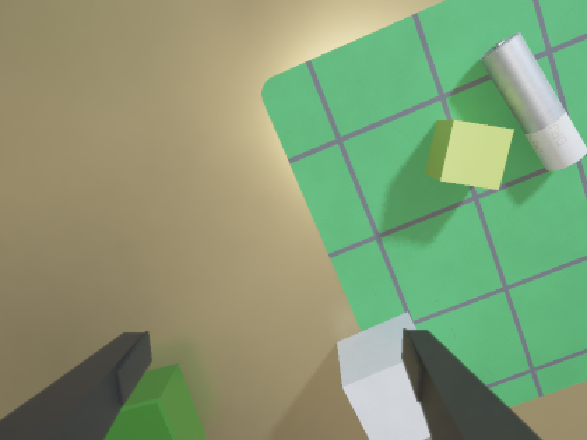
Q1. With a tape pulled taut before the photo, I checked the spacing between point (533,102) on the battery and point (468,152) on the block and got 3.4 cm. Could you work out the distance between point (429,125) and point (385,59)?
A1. 3.4 cm

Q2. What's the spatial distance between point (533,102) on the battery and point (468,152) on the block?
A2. That's given as 3.4 cm.

